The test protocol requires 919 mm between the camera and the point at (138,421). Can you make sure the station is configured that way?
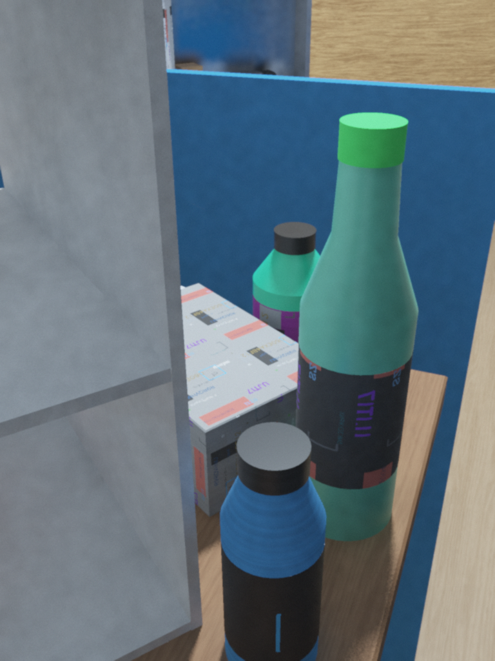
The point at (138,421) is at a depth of 328 mm.
